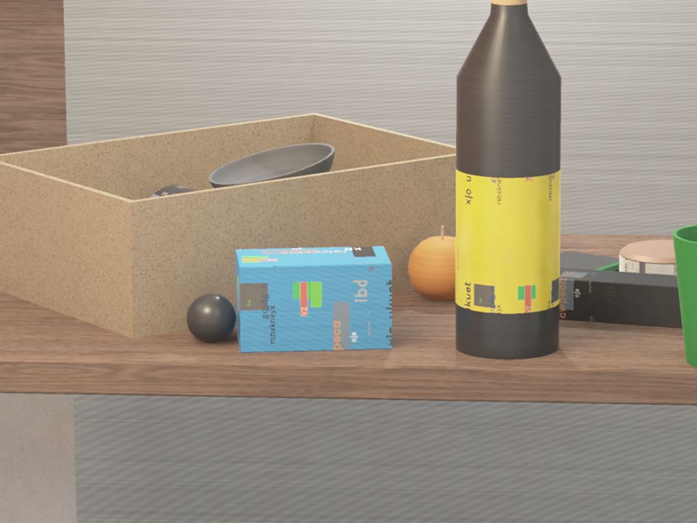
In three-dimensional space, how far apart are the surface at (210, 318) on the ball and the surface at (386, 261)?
About 0.5 feet.
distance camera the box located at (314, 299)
About 8.9 feet.
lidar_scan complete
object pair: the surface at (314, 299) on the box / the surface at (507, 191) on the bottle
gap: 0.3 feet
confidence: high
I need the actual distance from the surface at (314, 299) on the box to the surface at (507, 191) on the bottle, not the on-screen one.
0.3 feet.
